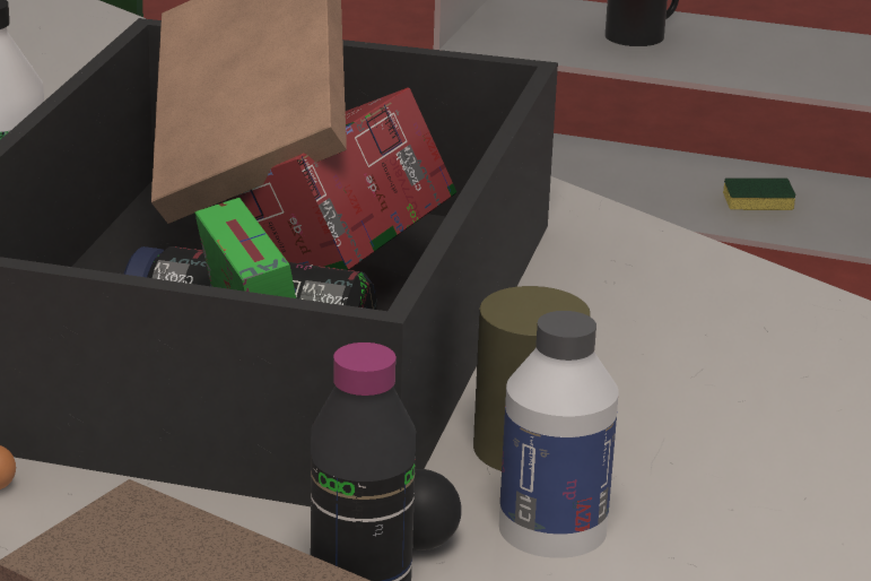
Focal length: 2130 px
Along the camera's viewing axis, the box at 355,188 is 130 cm out.
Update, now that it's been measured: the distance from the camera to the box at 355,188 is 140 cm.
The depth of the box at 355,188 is 140 cm.
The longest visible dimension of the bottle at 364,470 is 13 cm.
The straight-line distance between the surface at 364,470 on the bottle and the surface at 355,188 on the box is 34 cm.
